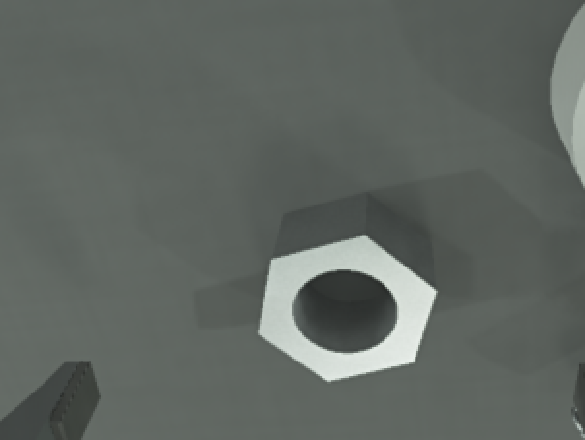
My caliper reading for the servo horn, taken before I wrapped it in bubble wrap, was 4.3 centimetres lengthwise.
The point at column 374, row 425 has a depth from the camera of 18.1 centimetres.
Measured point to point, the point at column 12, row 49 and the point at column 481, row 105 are 8.8 centimetres apart.
